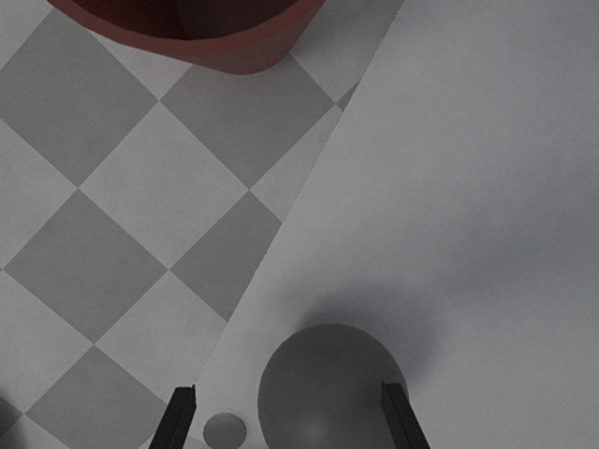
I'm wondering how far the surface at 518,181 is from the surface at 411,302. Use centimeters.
Approximately 7.9cm
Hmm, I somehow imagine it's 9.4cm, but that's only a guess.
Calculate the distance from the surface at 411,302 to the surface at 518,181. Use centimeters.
Approximately 7.9cm
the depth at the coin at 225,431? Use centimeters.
Approximately 21.3cm
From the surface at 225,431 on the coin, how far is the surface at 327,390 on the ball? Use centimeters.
Approximately 9.7cm
